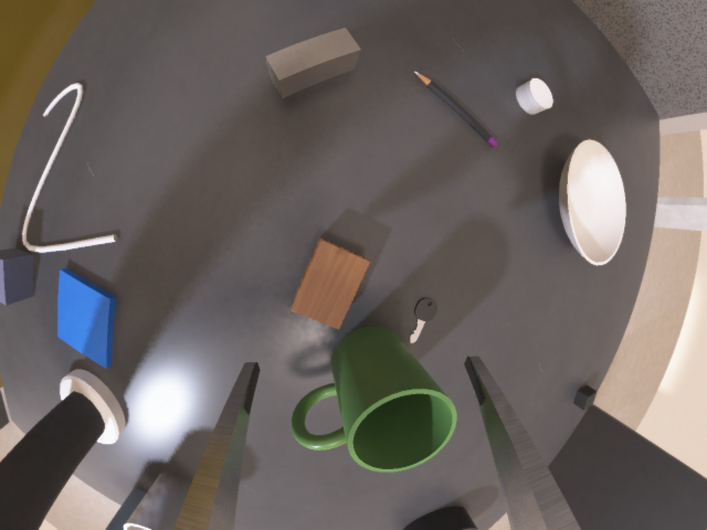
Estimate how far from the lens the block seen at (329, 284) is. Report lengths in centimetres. 19.2
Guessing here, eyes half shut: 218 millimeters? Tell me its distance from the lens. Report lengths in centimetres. 19.2
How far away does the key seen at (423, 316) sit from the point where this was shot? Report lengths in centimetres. 23.1
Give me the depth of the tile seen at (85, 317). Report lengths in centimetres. 17.4
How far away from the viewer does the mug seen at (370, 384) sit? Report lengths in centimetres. 14.7
